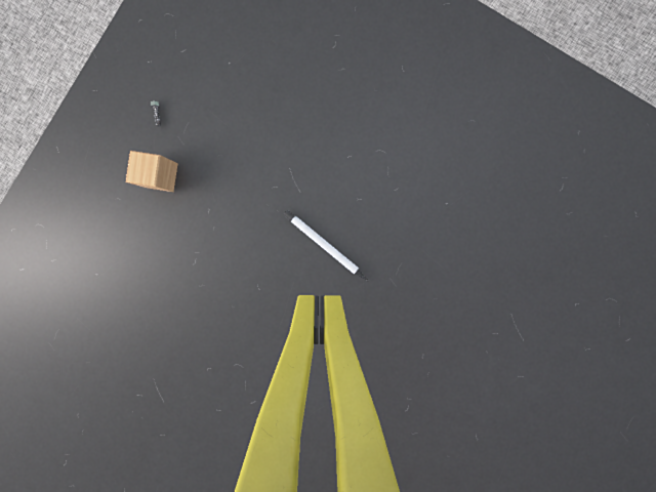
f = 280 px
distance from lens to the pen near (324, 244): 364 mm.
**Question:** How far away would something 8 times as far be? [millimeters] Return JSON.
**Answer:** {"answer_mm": 2912}

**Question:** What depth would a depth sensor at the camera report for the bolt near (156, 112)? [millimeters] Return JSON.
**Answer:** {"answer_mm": 379}

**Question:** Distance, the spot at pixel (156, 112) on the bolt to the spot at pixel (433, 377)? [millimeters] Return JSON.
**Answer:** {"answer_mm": 510}

